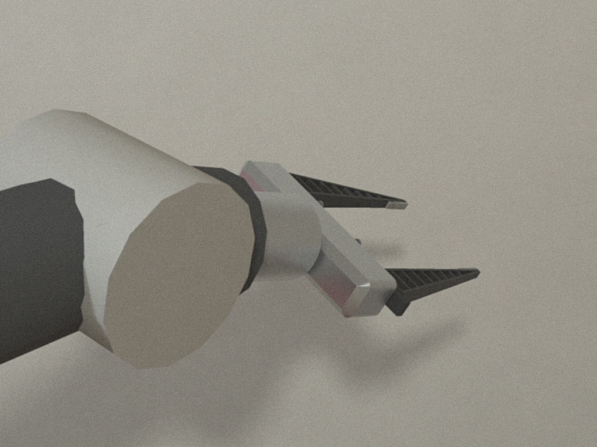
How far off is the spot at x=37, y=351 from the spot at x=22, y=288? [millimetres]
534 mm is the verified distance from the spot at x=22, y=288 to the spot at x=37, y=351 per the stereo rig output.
534 mm.
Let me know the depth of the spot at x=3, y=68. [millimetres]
Roughly 851 mm.
